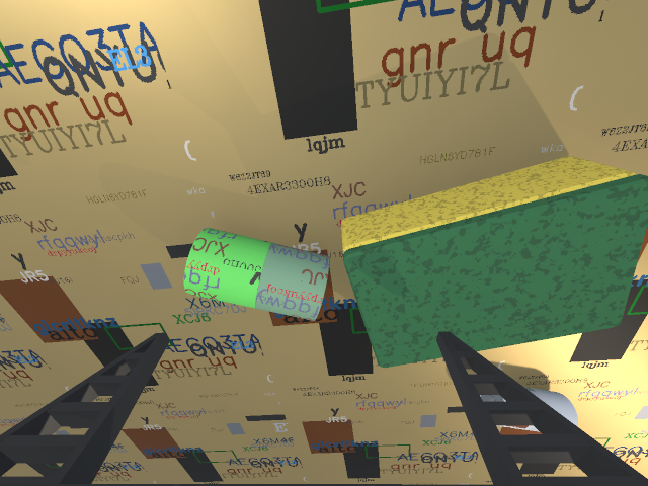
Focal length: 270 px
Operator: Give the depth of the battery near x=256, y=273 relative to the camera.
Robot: Roughly 11.8 centimeters from the viewpoint.
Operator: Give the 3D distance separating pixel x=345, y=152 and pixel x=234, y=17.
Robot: About 6.4 centimeters.
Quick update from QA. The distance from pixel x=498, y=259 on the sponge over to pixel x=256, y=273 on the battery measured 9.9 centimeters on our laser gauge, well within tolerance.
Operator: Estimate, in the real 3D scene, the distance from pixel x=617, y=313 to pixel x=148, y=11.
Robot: I get 22.4 centimeters.
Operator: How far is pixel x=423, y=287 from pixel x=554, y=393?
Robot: Straight line: 17.1 centimeters.
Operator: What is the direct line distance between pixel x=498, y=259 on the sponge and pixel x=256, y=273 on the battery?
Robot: It's 9.9 centimeters.
